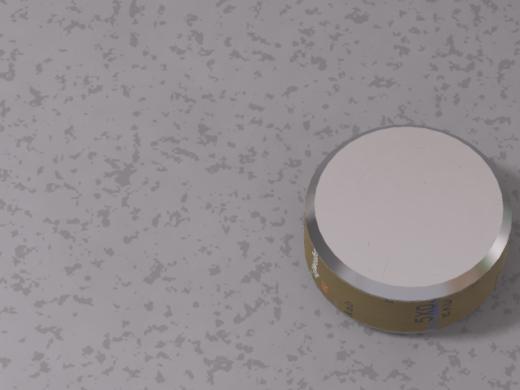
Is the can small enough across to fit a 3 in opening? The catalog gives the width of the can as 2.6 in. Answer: yep
